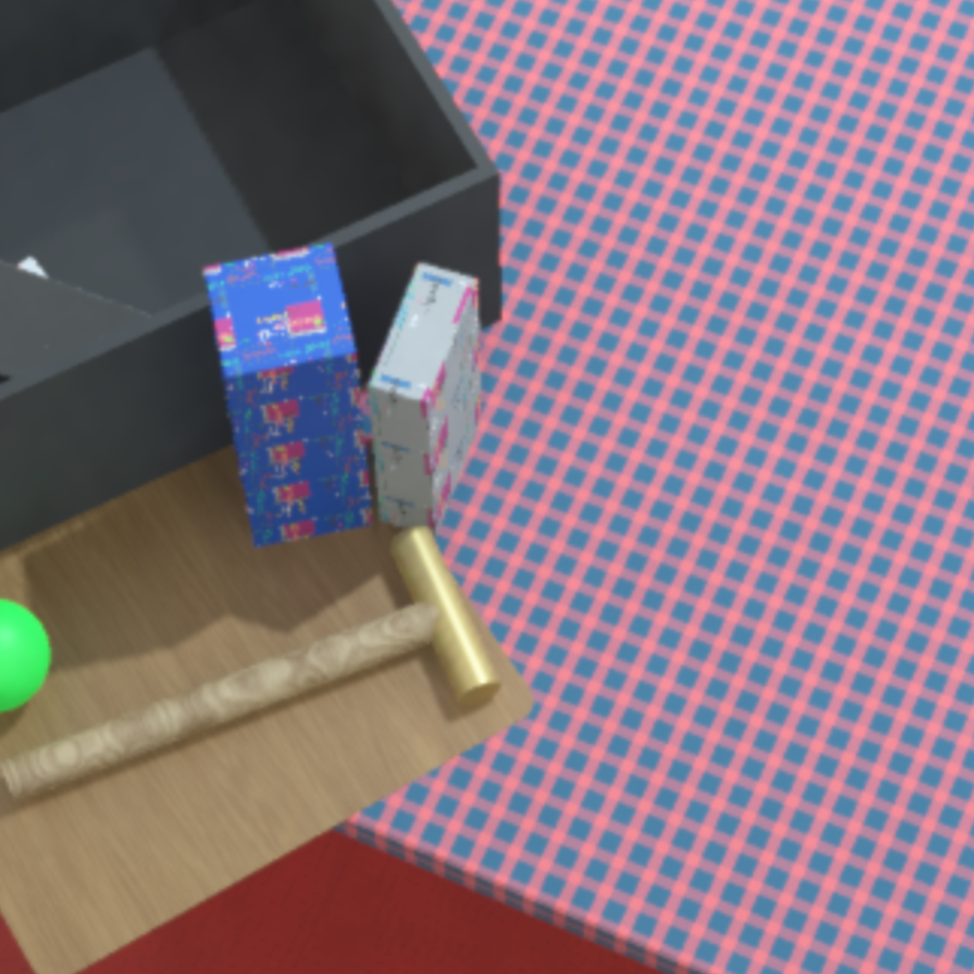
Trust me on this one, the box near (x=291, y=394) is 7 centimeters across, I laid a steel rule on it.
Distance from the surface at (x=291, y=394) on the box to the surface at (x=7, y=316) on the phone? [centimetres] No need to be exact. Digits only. 24
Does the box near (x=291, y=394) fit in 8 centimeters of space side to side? yep
